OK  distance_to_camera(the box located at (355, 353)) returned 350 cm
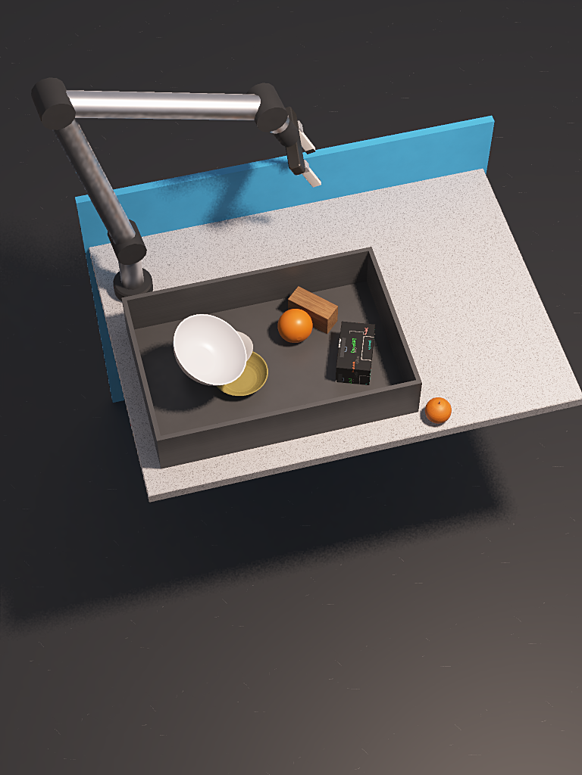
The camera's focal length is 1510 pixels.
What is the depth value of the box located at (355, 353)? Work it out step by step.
Distance = 350.0 cm, as given
No estimate is needed, so the answer is 350.0 cm.
